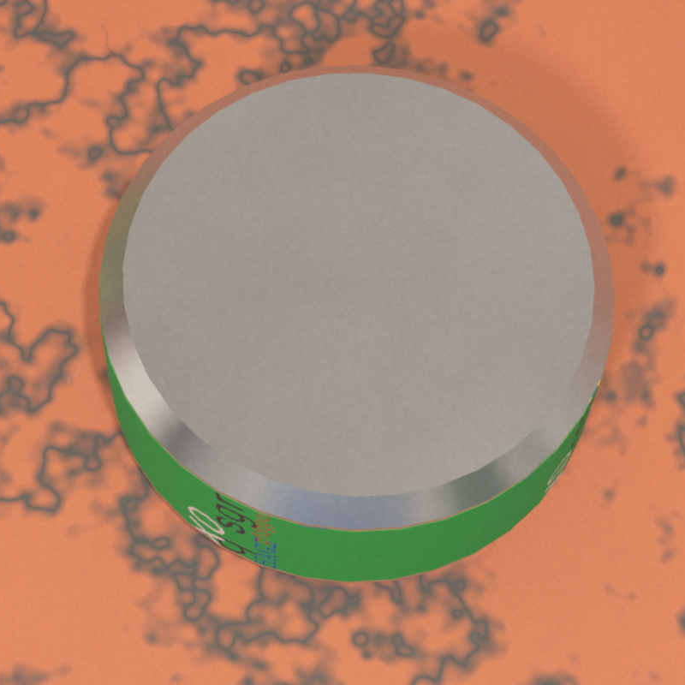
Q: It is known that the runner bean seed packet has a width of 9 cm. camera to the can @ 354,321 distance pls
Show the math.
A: True size ≈ 8.3 cm
Edge pixels: (100, 324), (612, 324)
Size in pixels = 612 - 100 = 512 px
Focal length ≈ 2190 px
Distance = focal length × true size / size in pixels = 2190 × 8.3 / 512 = 35.5 cm
